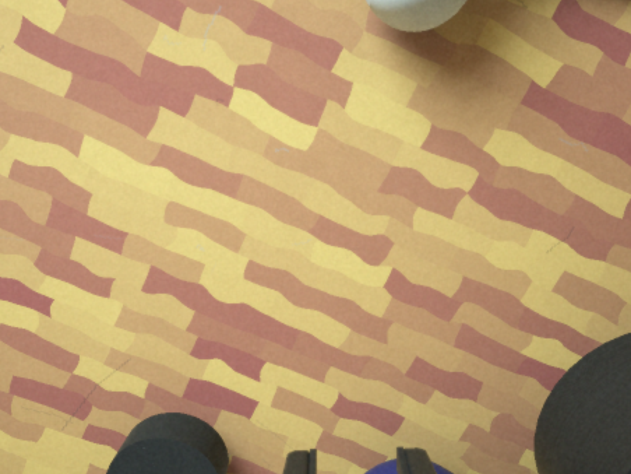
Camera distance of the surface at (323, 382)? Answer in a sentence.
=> That's 18.7 cm.
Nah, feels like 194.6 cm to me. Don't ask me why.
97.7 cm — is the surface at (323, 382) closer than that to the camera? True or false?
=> true
